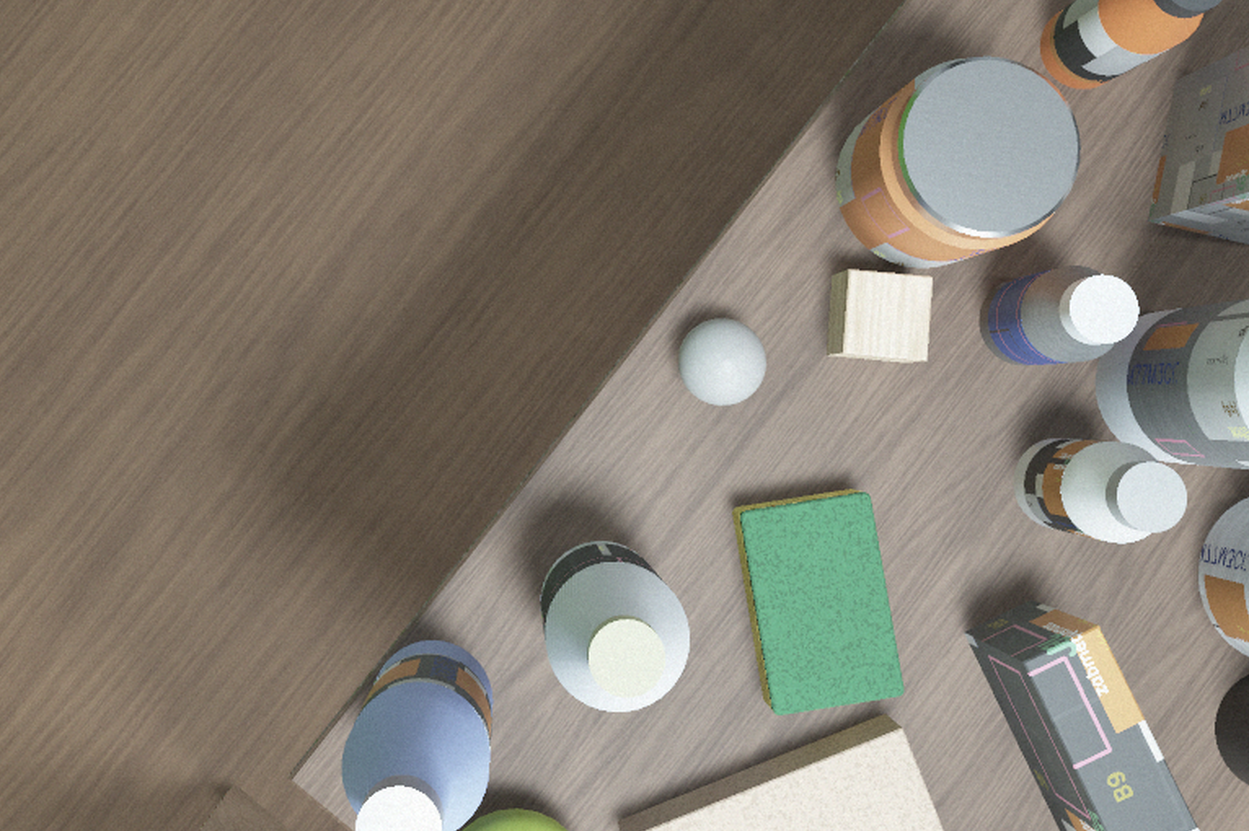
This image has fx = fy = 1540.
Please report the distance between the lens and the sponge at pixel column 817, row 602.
It's roughly 73.6 centimetres from the lens.
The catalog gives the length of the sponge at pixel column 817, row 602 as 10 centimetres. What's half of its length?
That comes to 5 centimetres.
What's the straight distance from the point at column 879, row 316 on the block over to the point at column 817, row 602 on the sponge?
14 centimetres
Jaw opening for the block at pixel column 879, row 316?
4.6 centimetres wide.
